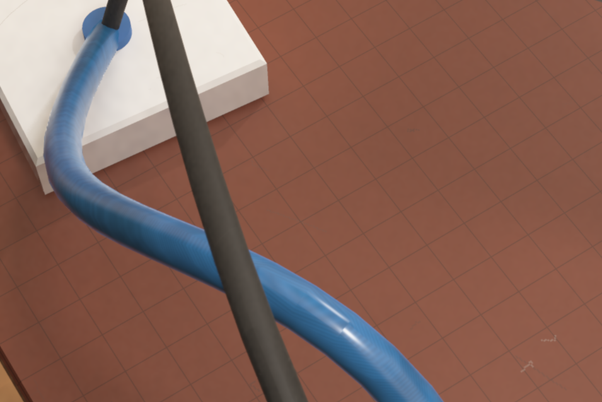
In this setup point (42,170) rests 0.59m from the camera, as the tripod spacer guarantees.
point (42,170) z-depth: 0.59m
